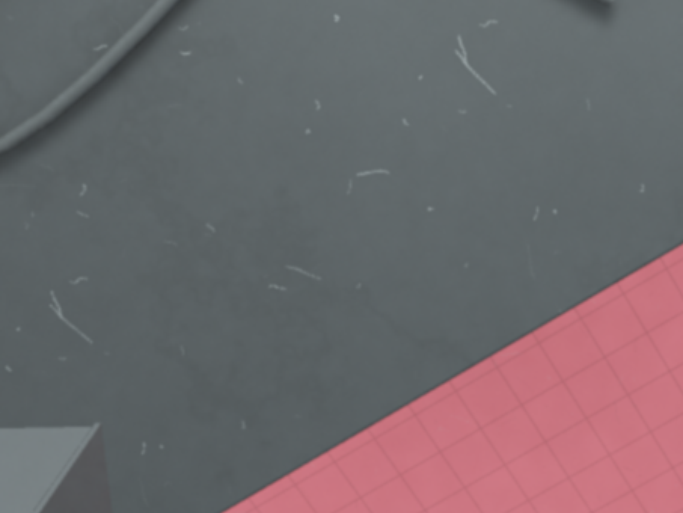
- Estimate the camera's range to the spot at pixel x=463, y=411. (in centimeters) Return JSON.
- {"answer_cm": 108.9}
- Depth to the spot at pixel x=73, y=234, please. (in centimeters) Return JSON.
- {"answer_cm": 37.6}
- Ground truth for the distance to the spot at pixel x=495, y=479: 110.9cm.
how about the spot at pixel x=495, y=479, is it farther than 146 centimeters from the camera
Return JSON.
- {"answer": false}
